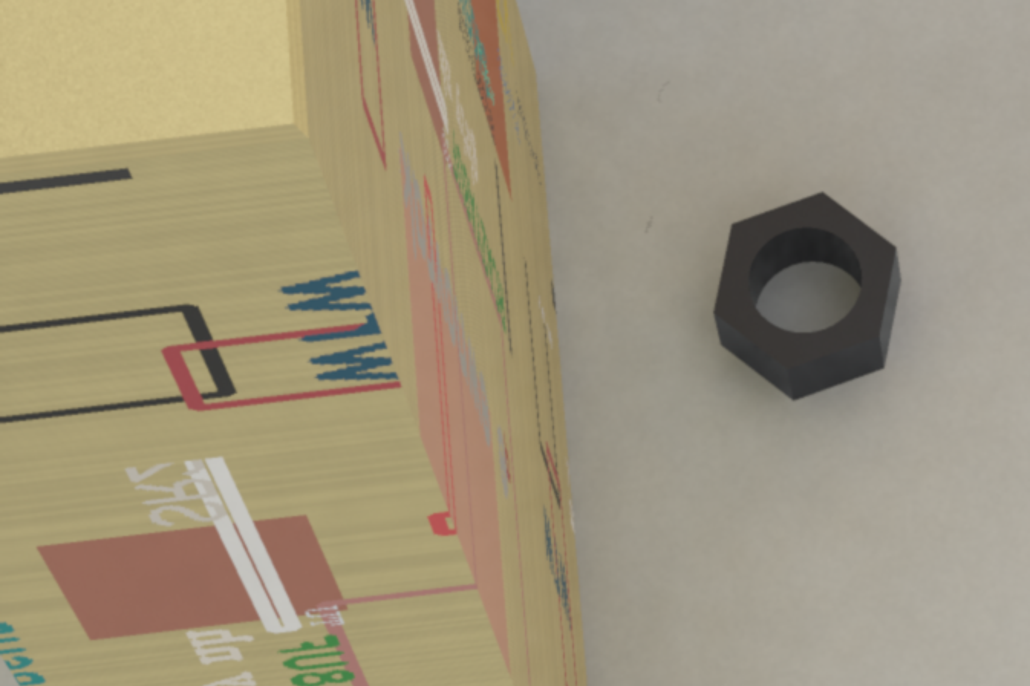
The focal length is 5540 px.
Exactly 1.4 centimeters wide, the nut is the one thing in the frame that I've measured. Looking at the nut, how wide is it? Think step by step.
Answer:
Physical span = 1.4 cm (given)
So the width is 1.4 cm.
